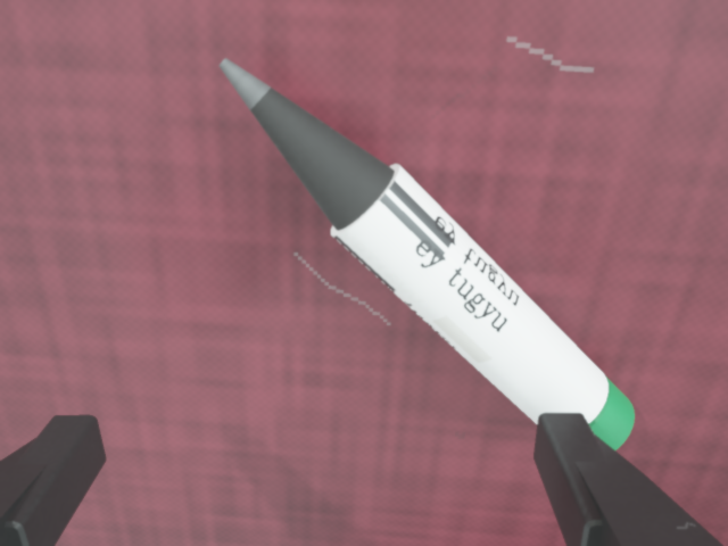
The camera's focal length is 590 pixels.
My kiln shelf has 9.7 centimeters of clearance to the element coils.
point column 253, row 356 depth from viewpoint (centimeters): 13
